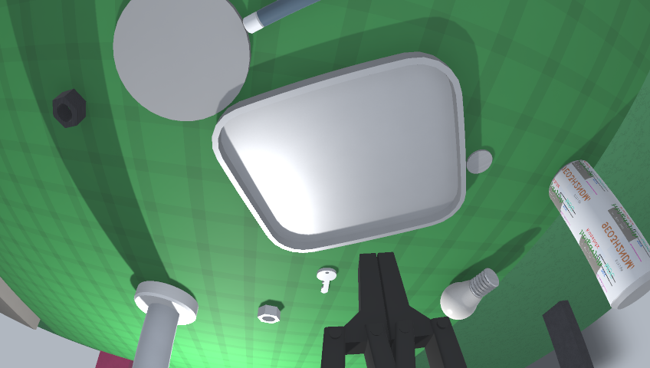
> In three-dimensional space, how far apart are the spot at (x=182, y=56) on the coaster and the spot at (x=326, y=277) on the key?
I'd say 0.254 m.
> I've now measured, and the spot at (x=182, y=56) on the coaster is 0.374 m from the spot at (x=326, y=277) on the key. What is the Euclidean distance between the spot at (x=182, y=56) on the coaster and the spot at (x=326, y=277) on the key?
It comes to 0.374 m.
